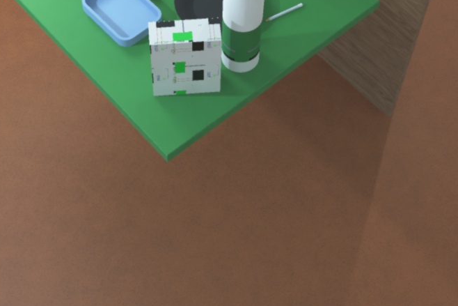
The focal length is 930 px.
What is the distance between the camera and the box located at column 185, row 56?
199 centimeters
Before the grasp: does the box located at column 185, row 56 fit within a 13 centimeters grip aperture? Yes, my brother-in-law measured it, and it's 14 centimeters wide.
no
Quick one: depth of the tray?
210 centimeters
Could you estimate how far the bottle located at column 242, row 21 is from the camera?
185 centimeters
